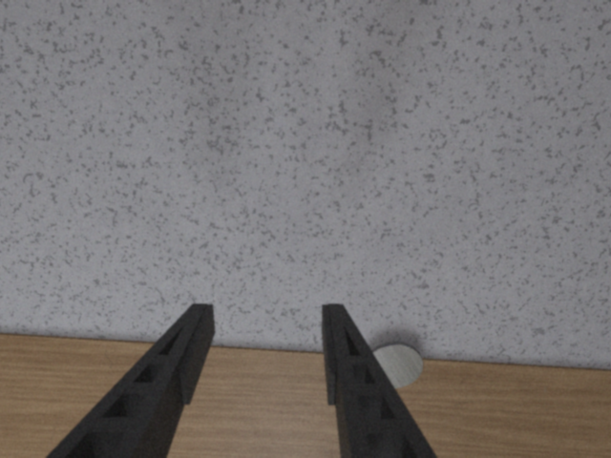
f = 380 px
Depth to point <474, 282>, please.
14.3 centimeters

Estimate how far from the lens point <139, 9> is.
10.6 centimeters

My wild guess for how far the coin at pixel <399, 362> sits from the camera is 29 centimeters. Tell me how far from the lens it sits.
15.4 centimeters

